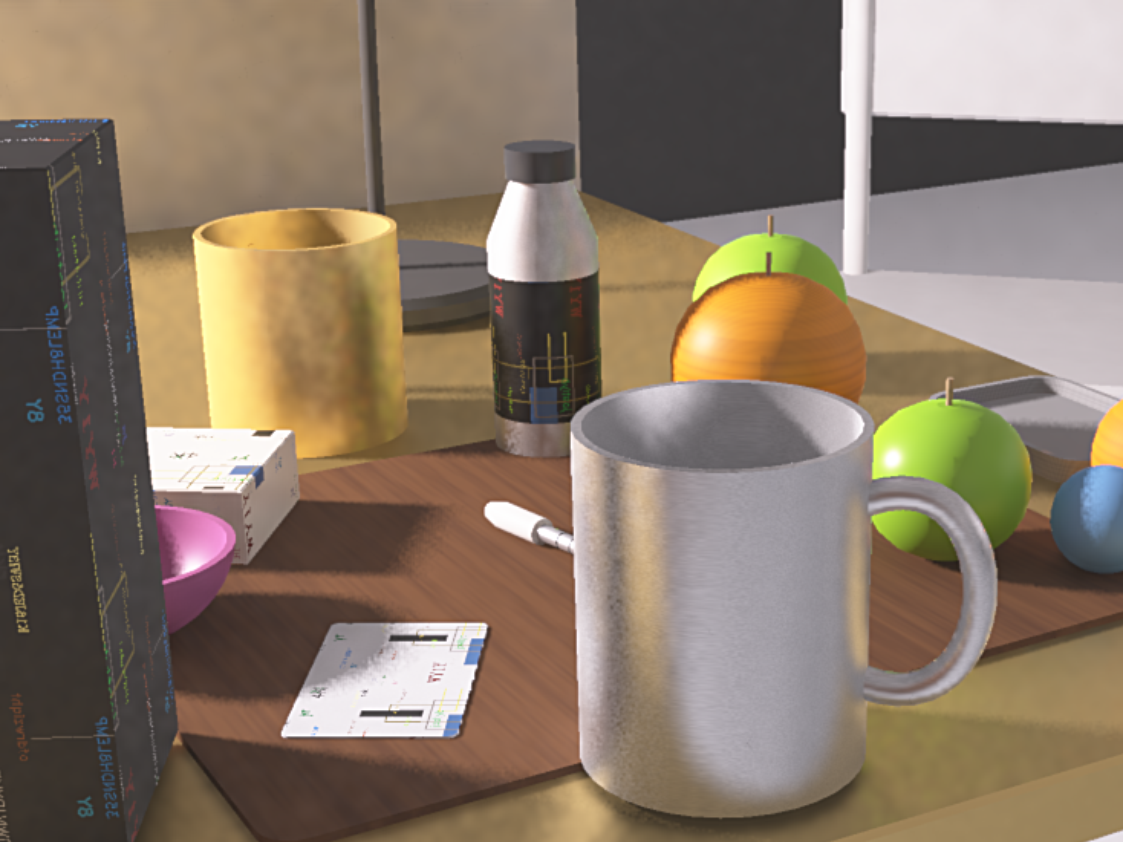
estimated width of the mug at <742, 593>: 11.9 cm
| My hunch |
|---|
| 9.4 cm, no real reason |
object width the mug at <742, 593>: 11.9 cm
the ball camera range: 70.3 cm
